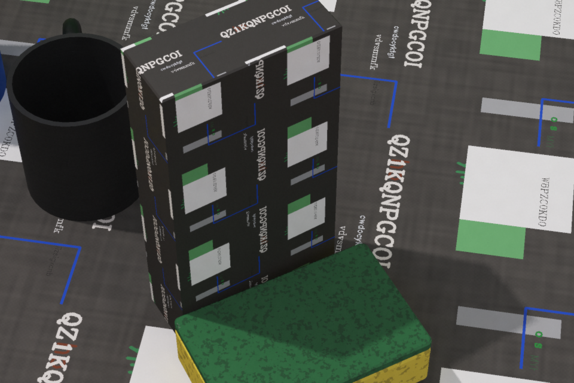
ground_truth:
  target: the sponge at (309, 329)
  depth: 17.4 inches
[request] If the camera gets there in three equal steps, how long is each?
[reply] 5.8 inches
